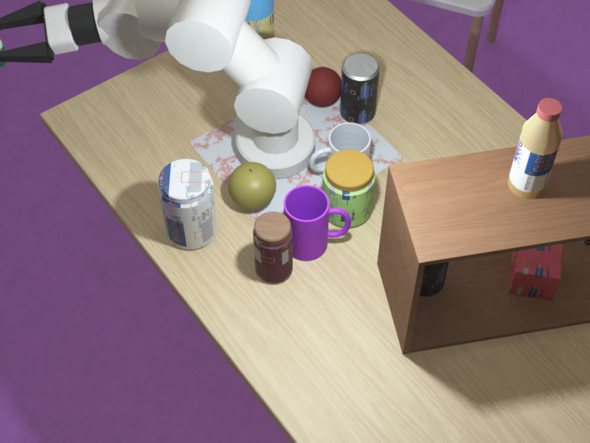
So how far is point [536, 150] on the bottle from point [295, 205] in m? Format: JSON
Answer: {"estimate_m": 0.45}
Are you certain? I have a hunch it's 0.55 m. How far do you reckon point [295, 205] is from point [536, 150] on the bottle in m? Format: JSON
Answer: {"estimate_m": 0.45}
